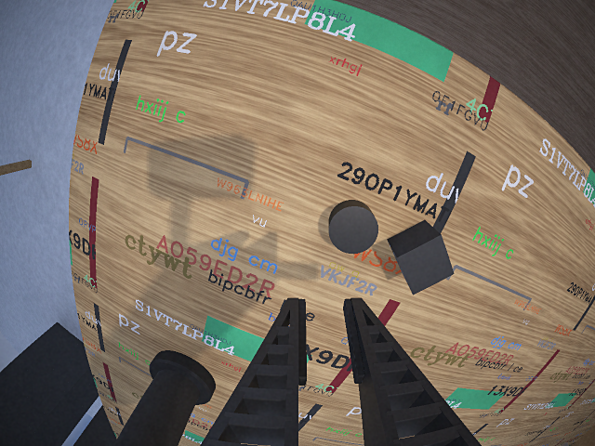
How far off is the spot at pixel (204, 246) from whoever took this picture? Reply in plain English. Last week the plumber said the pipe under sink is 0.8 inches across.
The camera is separated from the spot at pixel (204, 246) by 8.9 inches.
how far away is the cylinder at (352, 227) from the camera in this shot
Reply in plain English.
The camera is separated from the cylinder at (352, 227) by 7.3 inches.
